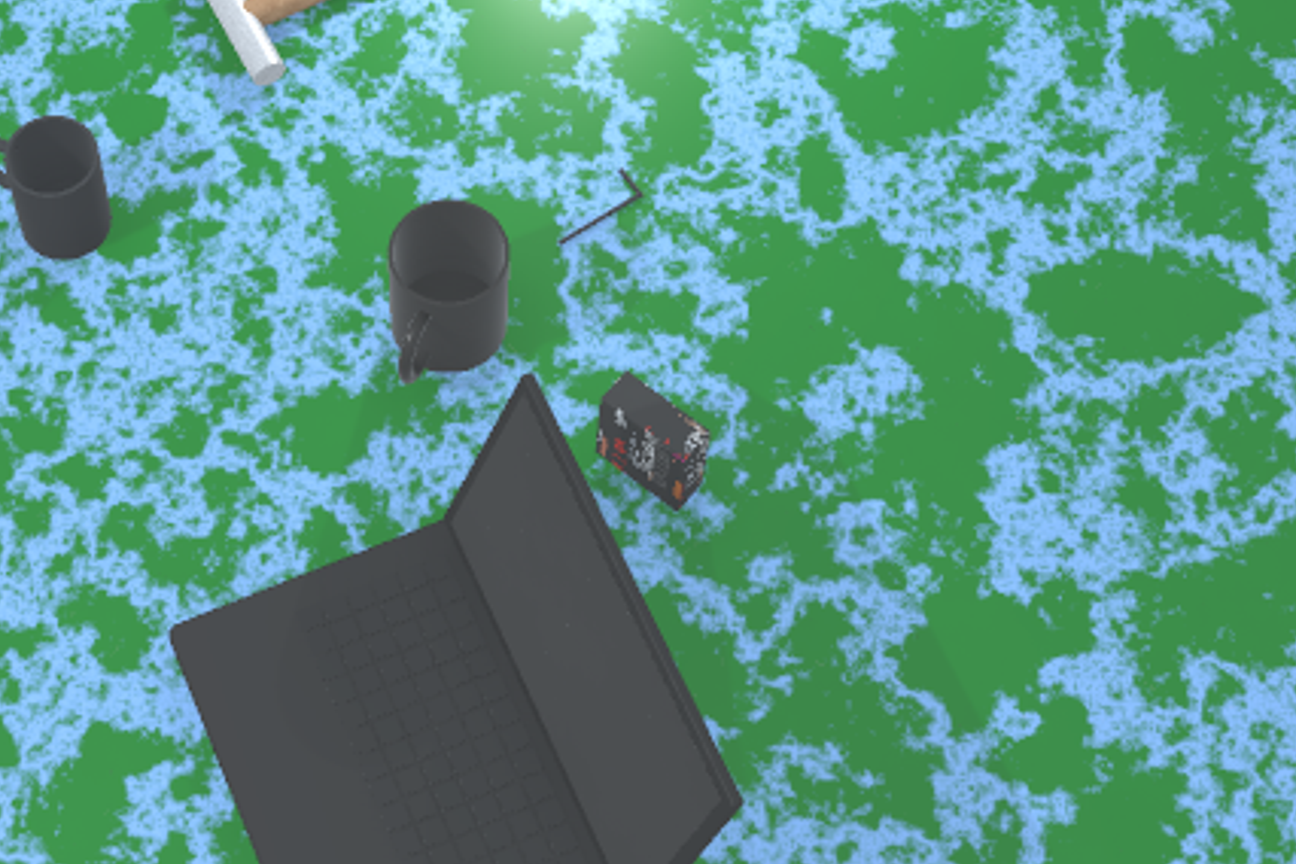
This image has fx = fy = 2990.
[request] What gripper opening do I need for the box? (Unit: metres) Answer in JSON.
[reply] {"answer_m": 0.09}
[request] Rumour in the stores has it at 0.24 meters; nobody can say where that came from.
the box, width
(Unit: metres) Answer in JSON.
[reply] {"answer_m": 0.09}
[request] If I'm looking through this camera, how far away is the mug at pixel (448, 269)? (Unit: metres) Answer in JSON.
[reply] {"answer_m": 2.18}
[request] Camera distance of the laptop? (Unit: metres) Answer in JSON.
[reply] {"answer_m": 2}
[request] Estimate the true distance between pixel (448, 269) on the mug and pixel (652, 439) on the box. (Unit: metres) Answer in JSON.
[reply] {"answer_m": 0.23}
